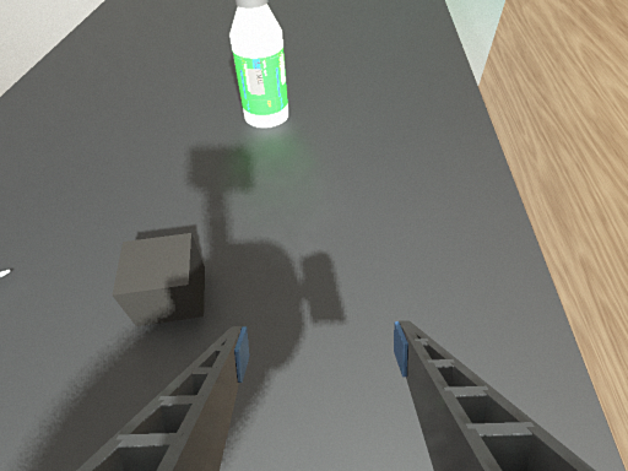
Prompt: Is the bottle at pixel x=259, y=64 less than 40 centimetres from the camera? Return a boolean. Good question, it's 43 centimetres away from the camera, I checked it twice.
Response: False.

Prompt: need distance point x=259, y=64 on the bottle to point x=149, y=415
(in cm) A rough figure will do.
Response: 40 centimetres.

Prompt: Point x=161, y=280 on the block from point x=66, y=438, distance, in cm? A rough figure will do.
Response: 12 centimetres.

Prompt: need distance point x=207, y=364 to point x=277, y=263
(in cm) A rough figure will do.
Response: 22 centimetres.

